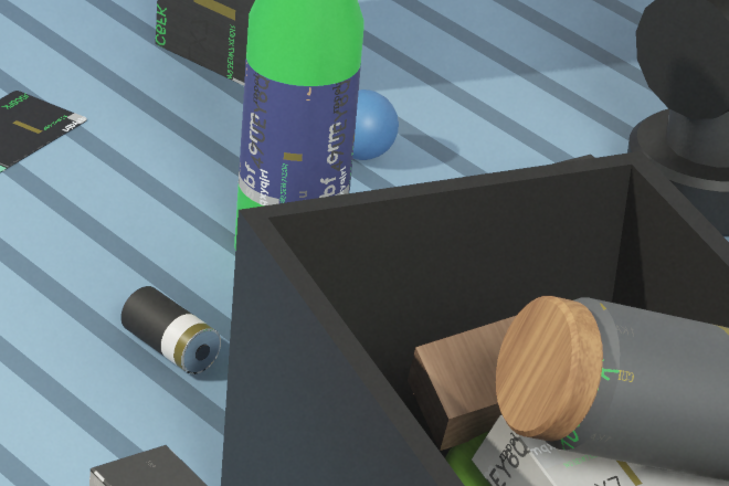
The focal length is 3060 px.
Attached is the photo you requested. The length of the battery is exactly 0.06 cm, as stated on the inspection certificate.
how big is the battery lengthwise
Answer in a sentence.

Roughly 0.06m. The 0.06 cm figure must have the wrong number or unit.

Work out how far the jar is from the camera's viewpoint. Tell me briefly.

Maybe 1.21m.

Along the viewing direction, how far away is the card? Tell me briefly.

Maybe 1.75m.

